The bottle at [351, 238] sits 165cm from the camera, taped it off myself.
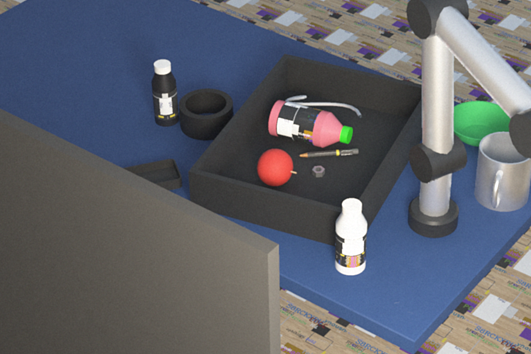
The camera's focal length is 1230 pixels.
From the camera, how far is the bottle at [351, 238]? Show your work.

Depth ≈ 165.0 cm, as given
So the depth is 165.0 cm.
